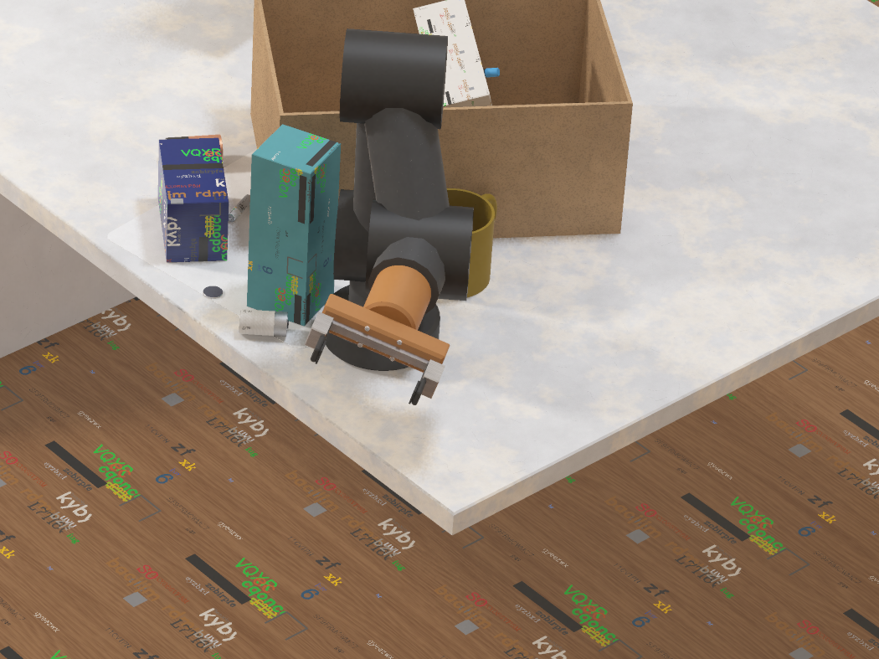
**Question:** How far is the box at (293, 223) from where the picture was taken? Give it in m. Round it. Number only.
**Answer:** 4.5

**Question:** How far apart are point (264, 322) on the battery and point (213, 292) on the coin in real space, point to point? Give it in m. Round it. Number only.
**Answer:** 0.1

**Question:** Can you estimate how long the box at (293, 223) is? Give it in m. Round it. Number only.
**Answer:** 0.2

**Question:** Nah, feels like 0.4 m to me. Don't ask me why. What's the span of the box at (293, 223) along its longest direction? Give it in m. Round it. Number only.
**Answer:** 0.2

